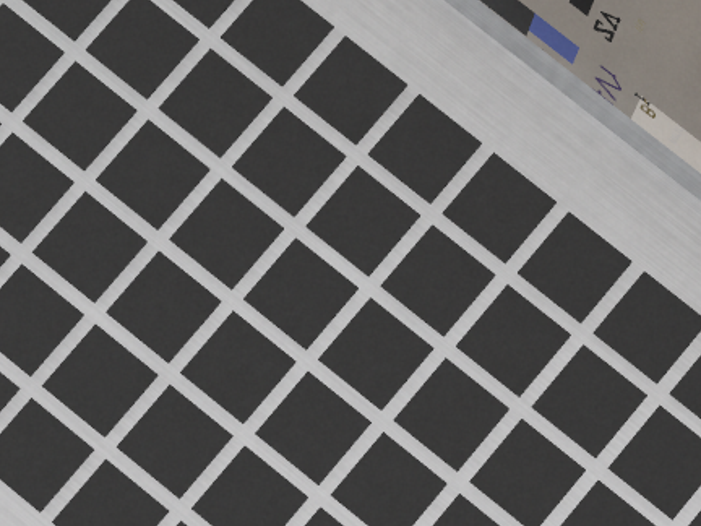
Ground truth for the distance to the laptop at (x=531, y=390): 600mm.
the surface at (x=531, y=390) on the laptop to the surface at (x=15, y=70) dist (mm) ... 120
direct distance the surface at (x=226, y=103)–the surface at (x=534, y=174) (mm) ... 62
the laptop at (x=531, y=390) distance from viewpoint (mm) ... 600
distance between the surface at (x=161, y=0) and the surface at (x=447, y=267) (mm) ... 79
